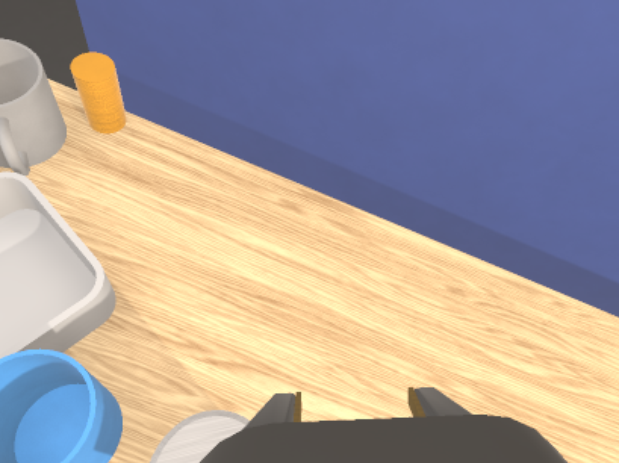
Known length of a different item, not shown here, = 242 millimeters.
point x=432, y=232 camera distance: 847 millimeters
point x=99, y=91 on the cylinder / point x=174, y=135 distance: 90 millimeters
